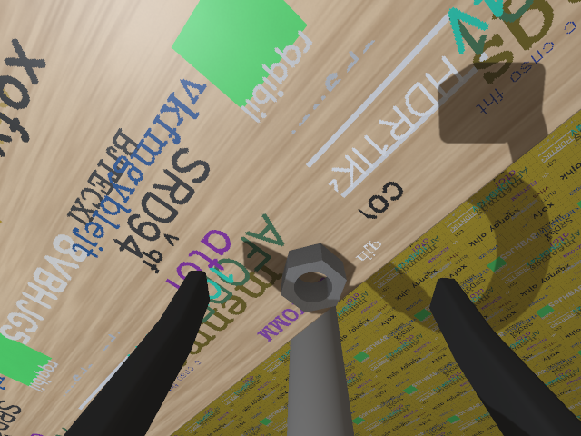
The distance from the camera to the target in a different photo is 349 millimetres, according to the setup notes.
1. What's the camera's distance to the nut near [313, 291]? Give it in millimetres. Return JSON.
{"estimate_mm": 183}
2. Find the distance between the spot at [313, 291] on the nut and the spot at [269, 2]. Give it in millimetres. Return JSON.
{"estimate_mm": 143}
